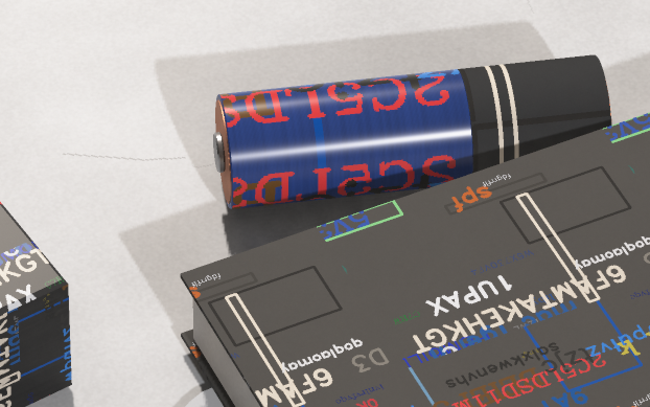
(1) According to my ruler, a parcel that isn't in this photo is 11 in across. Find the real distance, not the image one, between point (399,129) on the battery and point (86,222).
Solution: Roughly 2.4 in
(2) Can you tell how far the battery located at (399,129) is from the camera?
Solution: Roughly 36.6 in
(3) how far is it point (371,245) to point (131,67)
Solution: Roughly 3.1 in
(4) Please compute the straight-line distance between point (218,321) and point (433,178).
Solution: Roughly 2.3 in
